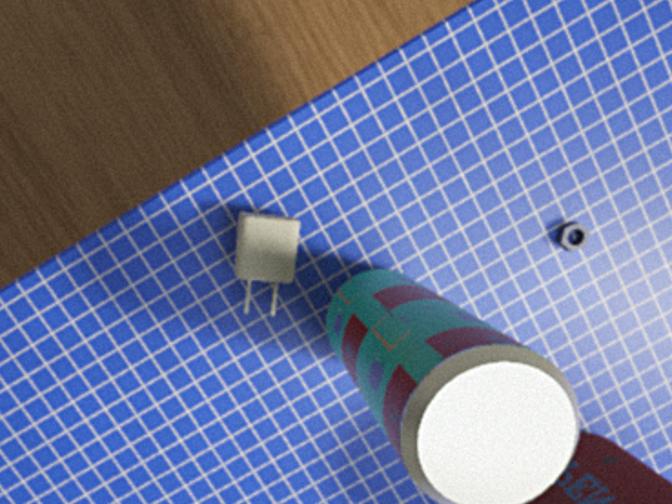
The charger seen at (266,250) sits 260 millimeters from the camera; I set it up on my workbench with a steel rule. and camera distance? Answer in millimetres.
260 millimeters

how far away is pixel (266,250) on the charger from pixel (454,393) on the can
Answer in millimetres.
120 millimeters

